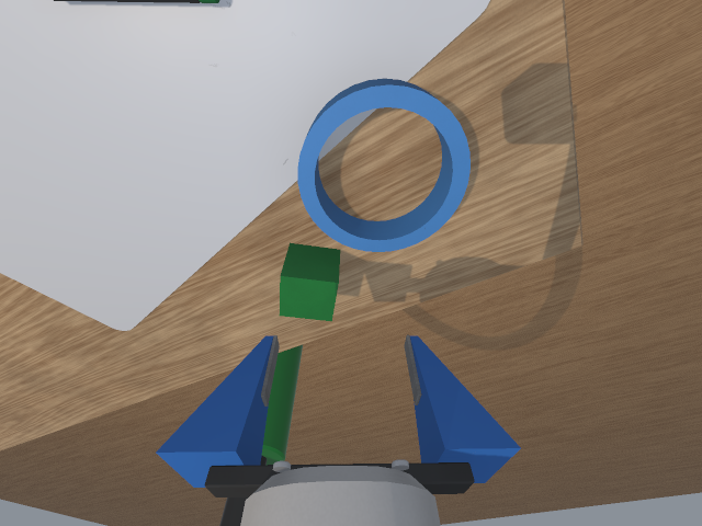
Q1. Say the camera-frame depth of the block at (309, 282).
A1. ~195 mm.

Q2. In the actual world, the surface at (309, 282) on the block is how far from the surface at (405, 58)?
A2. ~135 mm.

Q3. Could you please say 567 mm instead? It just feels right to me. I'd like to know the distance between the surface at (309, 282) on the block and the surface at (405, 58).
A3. ~135 mm.

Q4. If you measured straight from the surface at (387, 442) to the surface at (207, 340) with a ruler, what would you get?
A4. ~2153 mm.

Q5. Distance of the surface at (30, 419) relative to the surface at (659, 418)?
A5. ~2838 mm.

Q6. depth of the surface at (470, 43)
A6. ~149 mm.

